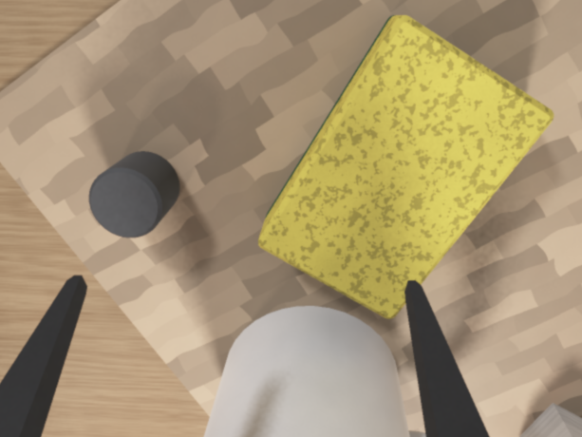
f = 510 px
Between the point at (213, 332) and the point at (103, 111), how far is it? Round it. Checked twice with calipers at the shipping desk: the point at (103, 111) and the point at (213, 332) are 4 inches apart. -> 4 inches.
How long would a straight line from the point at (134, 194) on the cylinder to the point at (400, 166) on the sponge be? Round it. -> 4 inches.
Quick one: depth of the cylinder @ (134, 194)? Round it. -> 7 inches.
